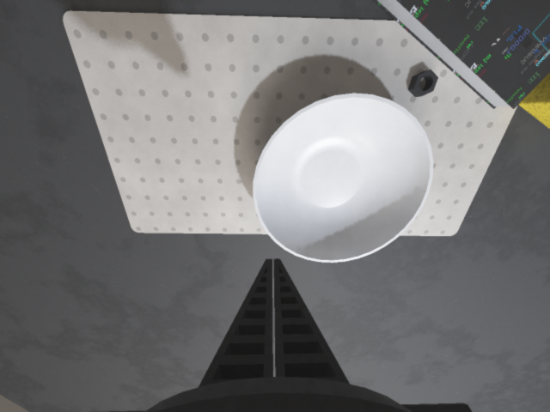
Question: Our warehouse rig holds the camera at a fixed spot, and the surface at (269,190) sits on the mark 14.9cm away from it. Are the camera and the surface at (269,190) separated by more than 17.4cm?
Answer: no

